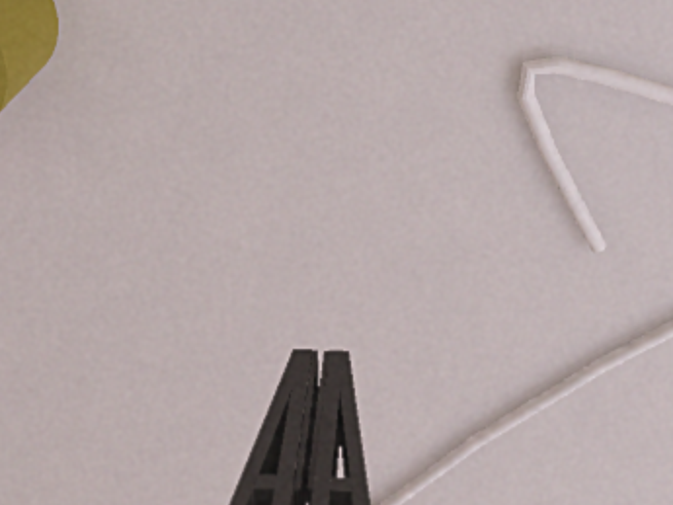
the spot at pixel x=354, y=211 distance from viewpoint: 21.1cm
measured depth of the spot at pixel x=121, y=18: 18.7cm
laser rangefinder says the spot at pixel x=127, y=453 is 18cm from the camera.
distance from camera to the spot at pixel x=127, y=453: 18cm
